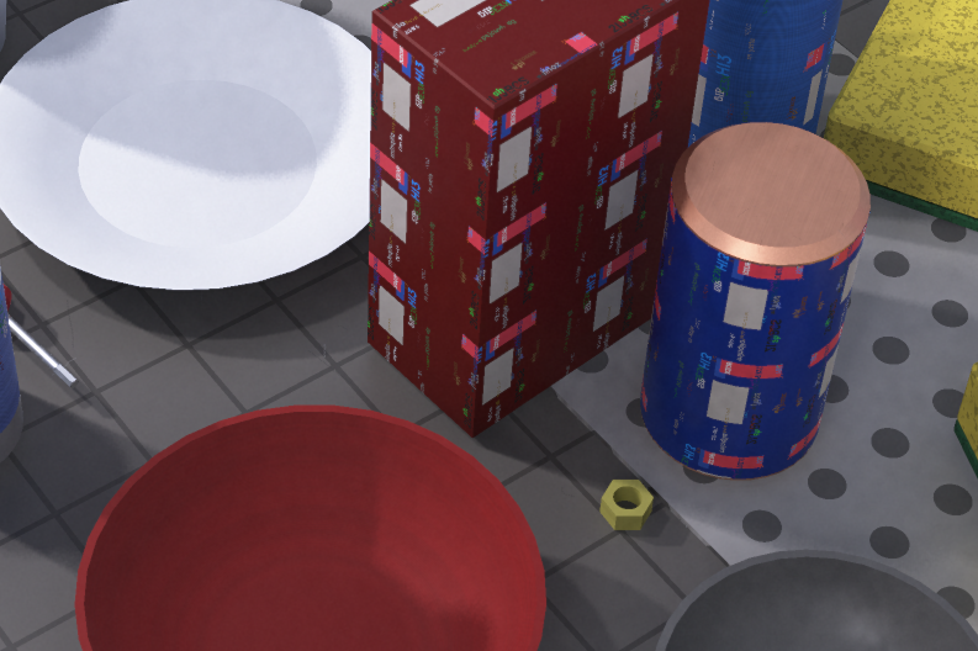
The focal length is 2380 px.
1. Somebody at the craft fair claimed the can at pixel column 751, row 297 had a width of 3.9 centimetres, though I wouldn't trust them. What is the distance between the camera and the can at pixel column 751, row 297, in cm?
78
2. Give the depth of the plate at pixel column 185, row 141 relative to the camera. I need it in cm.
96
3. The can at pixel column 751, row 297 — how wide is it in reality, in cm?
6.4
